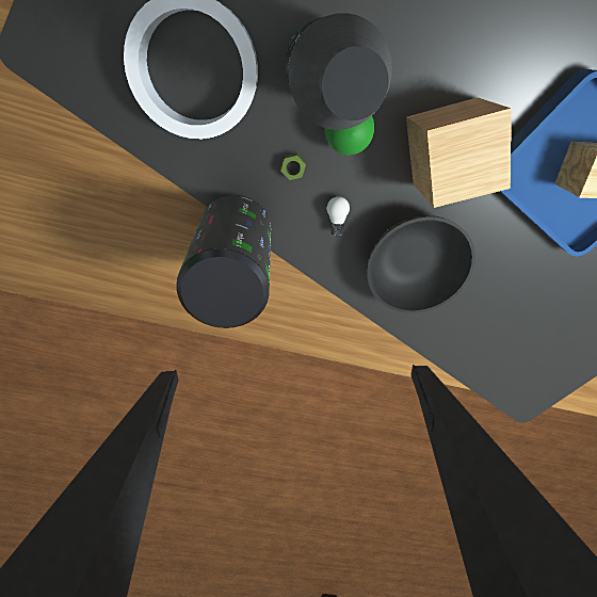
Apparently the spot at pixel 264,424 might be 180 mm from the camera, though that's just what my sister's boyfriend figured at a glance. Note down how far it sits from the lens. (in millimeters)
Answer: 1733
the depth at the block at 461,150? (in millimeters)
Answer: 318
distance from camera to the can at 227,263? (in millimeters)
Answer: 290
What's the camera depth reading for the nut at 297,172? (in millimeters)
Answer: 375
